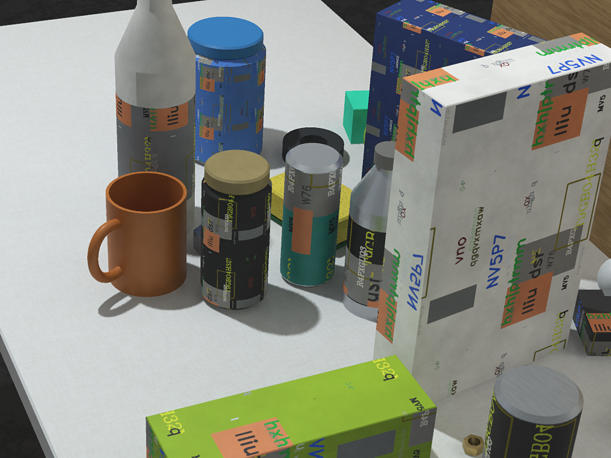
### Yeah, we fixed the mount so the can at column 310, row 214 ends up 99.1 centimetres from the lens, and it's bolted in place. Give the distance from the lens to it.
That's 99.1 centimetres.

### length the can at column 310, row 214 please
11.6 centimetres.

